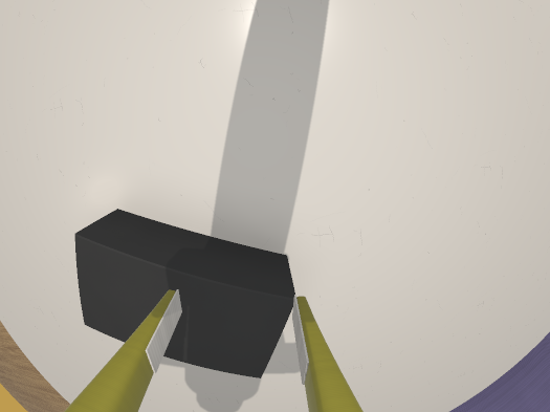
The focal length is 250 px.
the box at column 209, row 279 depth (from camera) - 12 centimeters.
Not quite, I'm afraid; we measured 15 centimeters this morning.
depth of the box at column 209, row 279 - 15 centimeters.
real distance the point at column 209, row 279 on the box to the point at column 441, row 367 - 42 centimeters.
